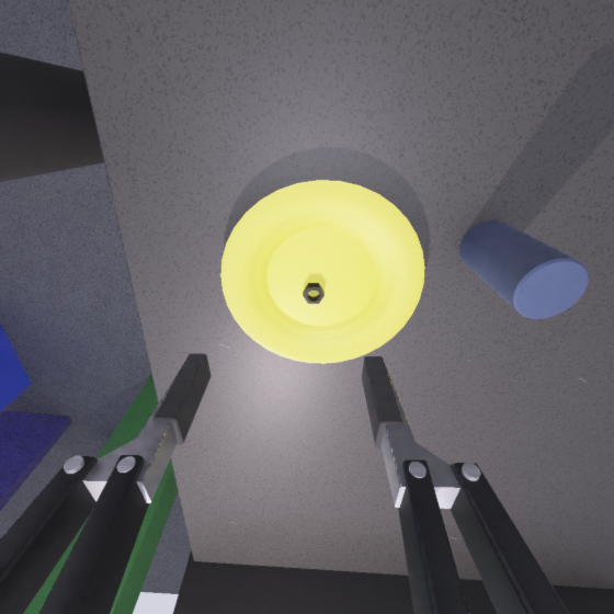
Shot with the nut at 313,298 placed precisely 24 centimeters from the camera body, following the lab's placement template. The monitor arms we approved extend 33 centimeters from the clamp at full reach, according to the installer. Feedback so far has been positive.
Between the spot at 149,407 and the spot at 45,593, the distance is 61 centimeters.
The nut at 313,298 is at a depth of 24 centimeters.
